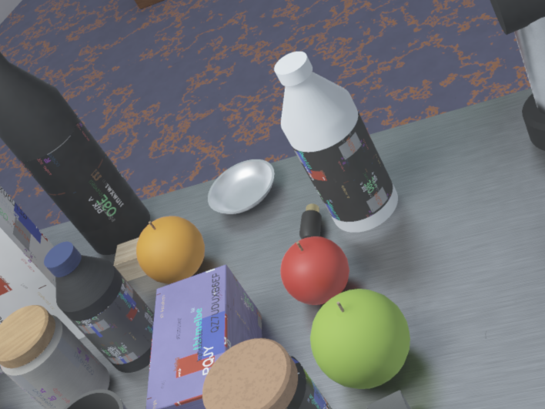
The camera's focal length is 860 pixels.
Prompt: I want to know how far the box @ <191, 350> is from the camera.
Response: ~692 mm

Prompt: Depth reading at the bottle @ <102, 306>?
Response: ~758 mm

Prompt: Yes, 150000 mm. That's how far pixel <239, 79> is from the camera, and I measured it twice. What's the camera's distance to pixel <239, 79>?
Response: That 150000 mm doesn't fit this picture. I'd estimate 2871 mm.

